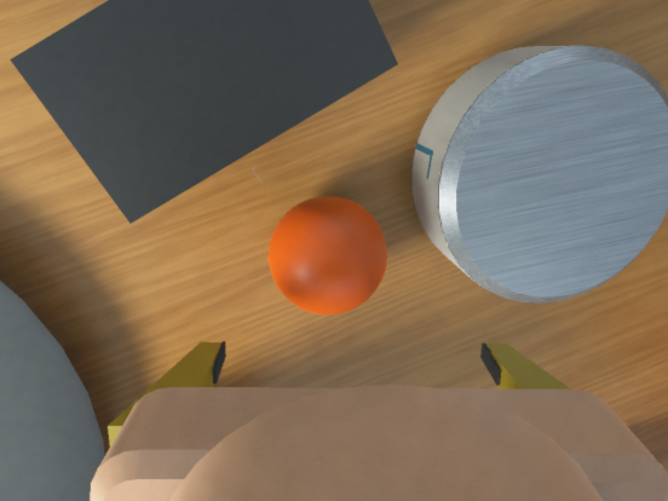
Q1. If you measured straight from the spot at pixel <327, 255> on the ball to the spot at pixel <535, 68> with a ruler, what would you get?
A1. Going straight from the spot at pixel <327, 255> on the ball to the spot at pixel <535, 68> covers 83 mm.

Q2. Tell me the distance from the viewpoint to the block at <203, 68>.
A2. The z-distance from the camera to the block at <203, 68> is 157 mm.

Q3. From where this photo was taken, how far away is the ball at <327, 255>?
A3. Relative to the camera, the ball at <327, 255> sits at a depth of 175 mm.

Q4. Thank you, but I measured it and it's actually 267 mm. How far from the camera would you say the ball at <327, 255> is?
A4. The ball at <327, 255> has a depth from the camera of 267 mm.

